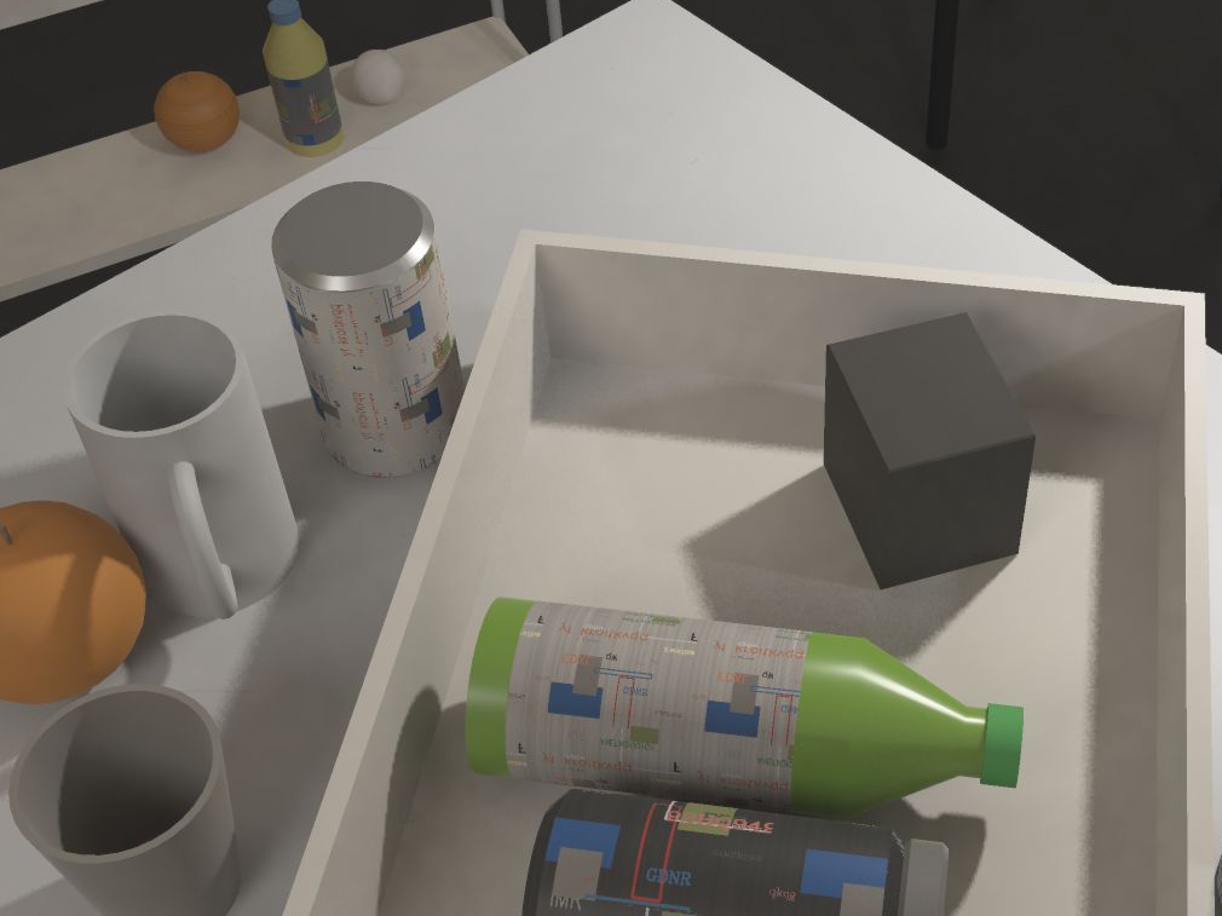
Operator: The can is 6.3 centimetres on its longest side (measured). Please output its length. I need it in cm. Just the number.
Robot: 6.3
